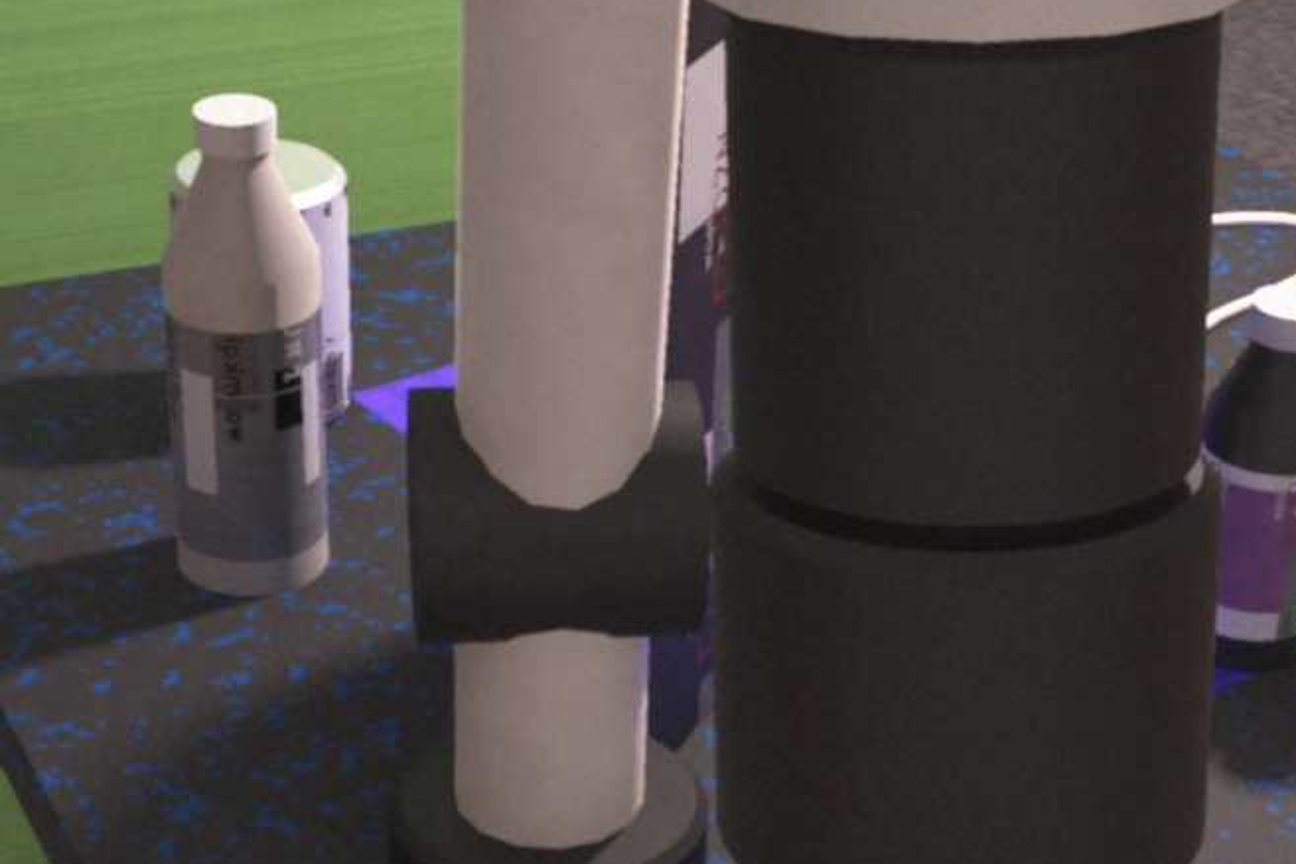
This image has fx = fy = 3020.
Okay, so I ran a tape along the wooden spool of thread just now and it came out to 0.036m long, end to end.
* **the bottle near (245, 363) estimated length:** 0.195m
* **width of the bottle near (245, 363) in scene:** 0.057m
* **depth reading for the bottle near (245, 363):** 1.129m
